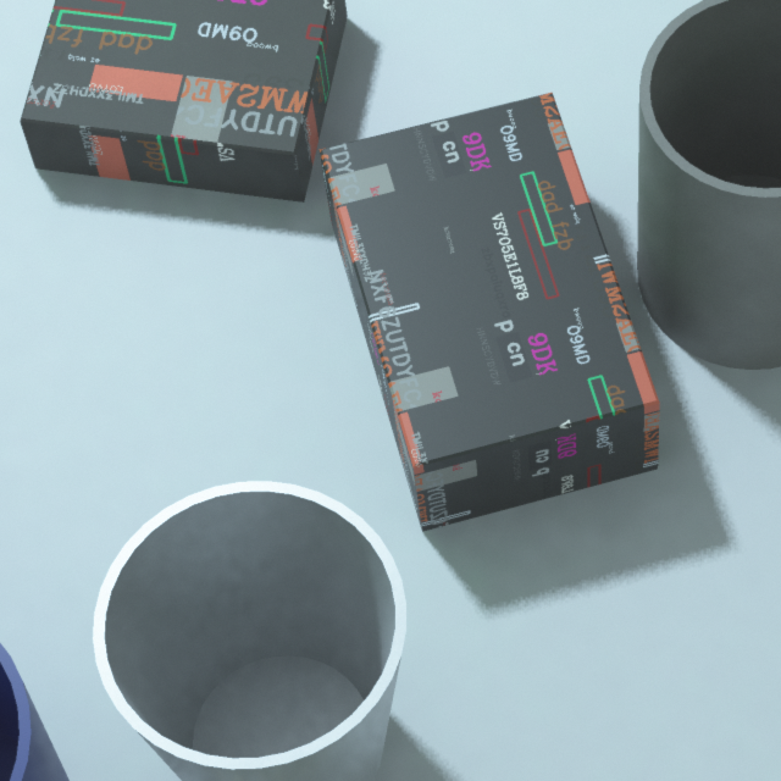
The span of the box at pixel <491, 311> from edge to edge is 77 millimeters.
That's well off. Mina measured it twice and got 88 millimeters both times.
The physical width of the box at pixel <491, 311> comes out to 88 millimeters.
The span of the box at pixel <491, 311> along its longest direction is 140 millimeters.
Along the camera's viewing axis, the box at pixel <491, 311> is 989 millimeters out.
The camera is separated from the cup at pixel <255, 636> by 967 millimeters.
